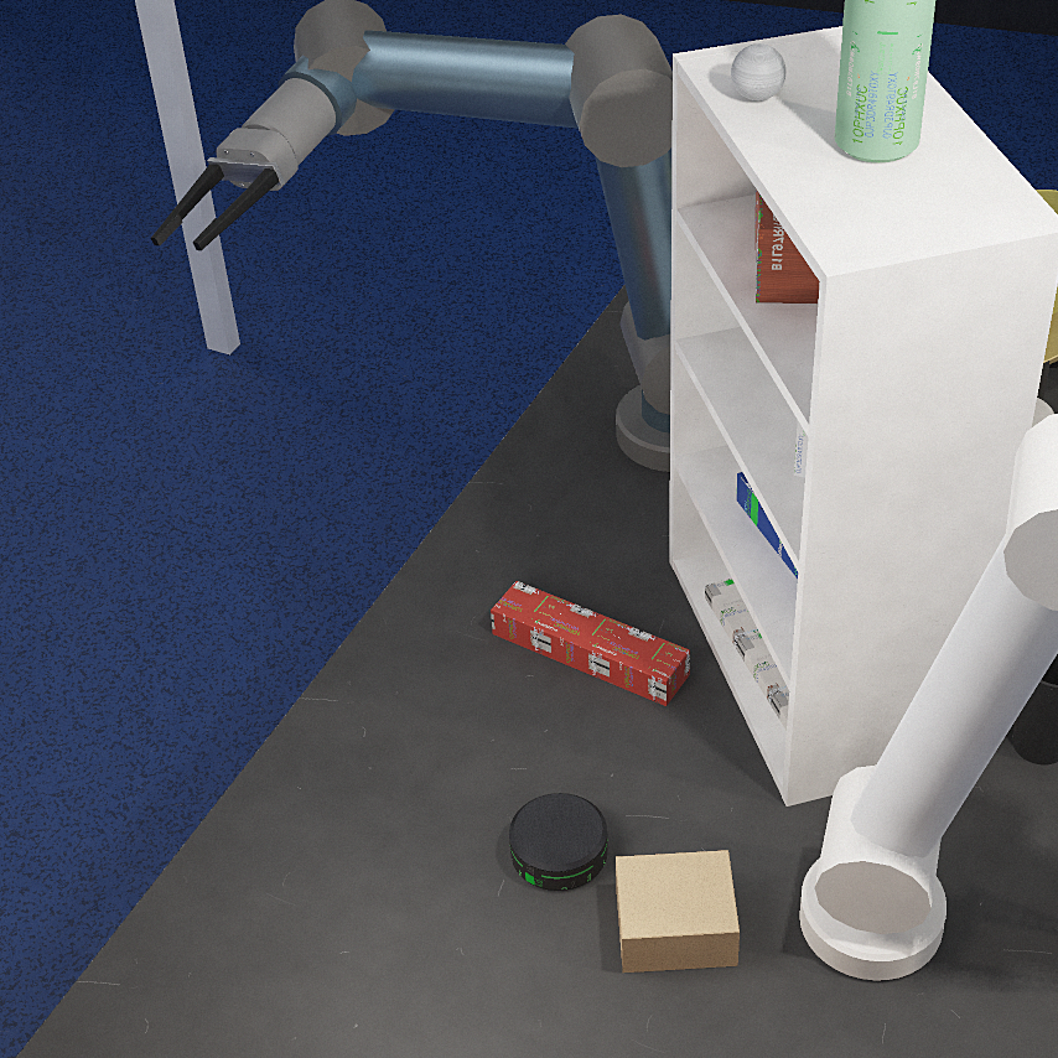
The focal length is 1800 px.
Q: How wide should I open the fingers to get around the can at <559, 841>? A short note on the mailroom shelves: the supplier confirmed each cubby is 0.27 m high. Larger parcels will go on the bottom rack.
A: About 0.08 m across.
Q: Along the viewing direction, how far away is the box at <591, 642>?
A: Somewhere near 1.72 m.
